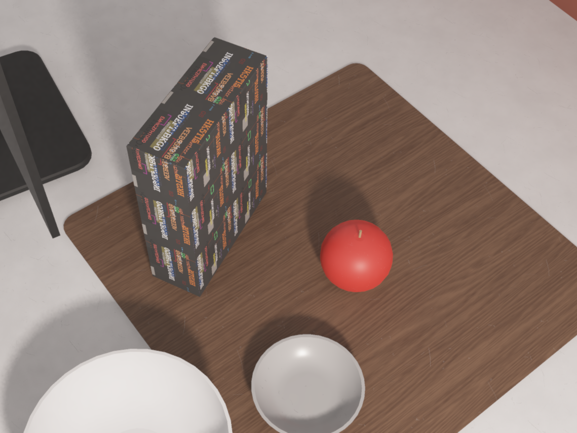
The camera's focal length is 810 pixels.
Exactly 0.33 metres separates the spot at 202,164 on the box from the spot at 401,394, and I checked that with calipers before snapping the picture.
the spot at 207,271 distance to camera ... 0.929 metres
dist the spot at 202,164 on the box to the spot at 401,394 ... 0.33 metres
